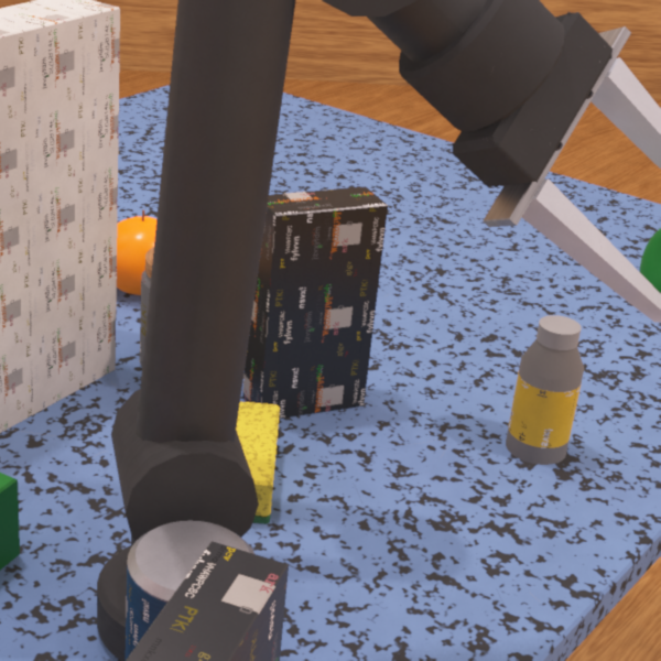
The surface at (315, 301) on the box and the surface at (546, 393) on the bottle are 0.182 metres apart.
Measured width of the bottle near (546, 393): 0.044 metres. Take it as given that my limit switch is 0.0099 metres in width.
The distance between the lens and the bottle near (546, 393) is 0.924 metres.
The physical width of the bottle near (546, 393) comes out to 0.044 metres.
